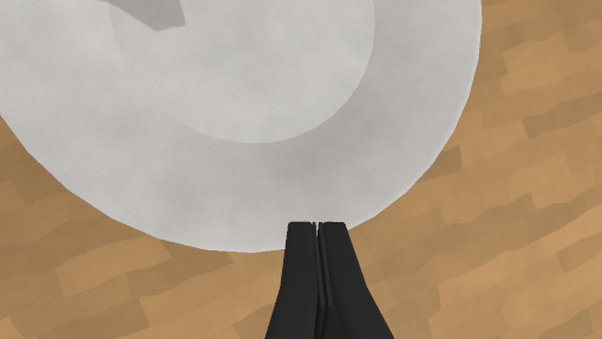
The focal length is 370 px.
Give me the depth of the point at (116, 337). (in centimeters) 16.4 cm.
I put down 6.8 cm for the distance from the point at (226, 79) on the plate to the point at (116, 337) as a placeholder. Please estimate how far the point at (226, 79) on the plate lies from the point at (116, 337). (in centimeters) 12.9 cm.
